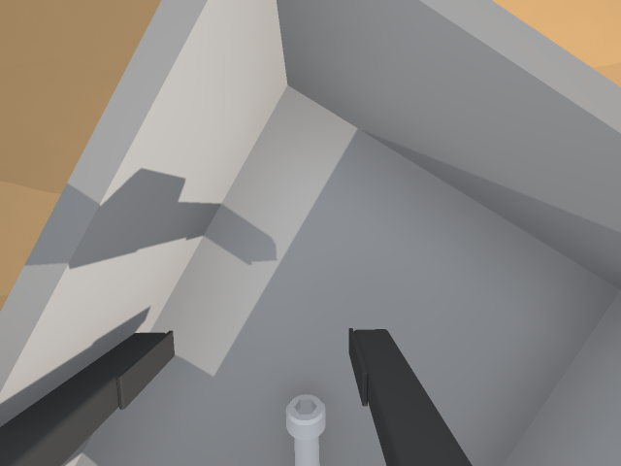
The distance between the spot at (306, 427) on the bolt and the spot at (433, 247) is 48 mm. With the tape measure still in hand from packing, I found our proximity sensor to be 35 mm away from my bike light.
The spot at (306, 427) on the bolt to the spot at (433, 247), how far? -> I get 48 mm.
